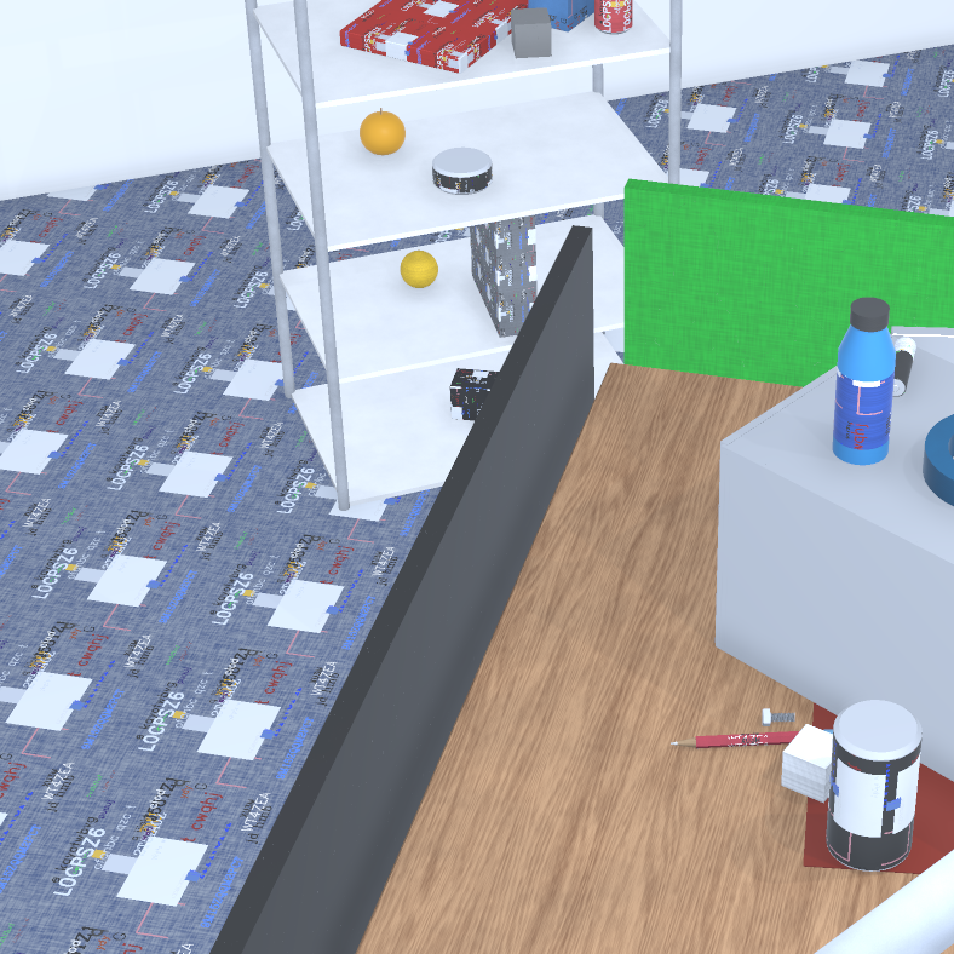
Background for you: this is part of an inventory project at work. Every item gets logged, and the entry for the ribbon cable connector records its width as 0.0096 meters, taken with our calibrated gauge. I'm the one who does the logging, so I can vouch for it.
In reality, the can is 0.06 meters wide.
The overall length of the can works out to 0.13 meters.
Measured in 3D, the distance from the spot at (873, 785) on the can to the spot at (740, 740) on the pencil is 0.19 meters.
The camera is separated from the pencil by 1.92 meters.
